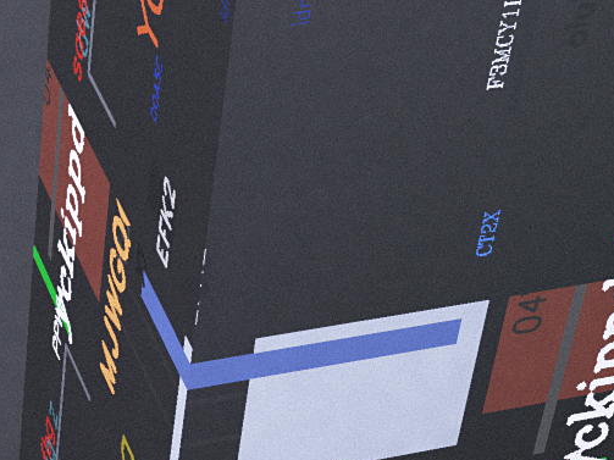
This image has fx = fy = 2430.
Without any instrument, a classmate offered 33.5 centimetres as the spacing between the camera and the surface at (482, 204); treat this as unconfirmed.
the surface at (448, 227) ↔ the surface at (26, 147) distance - 29.7 centimetres
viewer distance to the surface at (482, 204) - 29.6 centimetres
